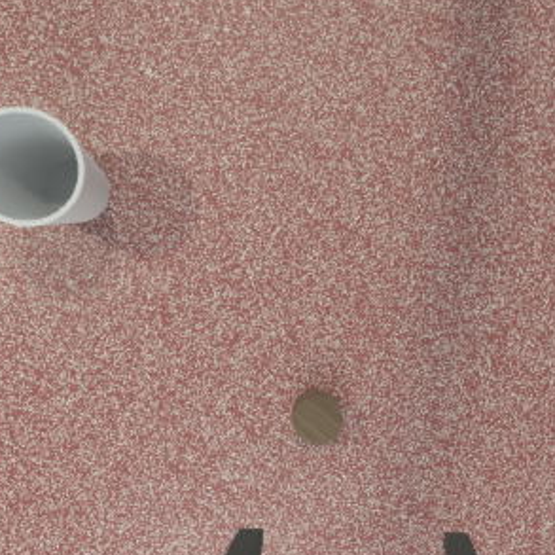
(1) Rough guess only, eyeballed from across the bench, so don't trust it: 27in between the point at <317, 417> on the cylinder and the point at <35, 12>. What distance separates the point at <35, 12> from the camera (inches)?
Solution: 17.9in
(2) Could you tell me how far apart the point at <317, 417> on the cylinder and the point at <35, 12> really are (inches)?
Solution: 13.4in
